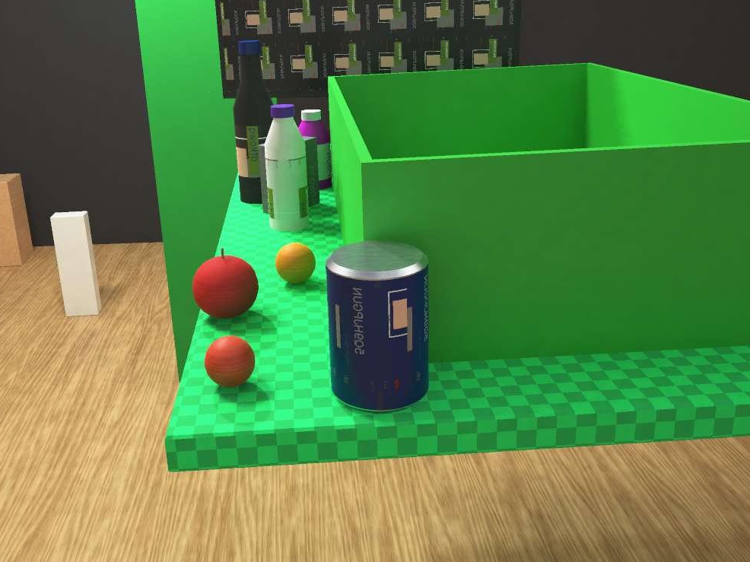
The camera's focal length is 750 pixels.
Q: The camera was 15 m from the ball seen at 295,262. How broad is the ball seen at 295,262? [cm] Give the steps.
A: 15 m can't be right, so I'll go by the picture.
Depth: about 77.4 cm
Edges: (275, 263), (315, 263)
Size in pixels = 315 - 275 = 40 px
Physical size = depth * size in pixels / focal length = 77.4 * 40 / 750 = 4.1 cm
